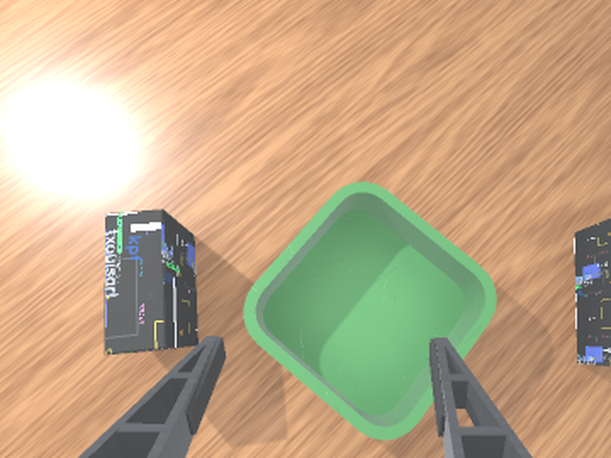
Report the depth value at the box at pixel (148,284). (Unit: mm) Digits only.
286

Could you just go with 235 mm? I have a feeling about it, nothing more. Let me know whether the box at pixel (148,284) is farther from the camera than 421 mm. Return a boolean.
false

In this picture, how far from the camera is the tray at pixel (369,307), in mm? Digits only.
354

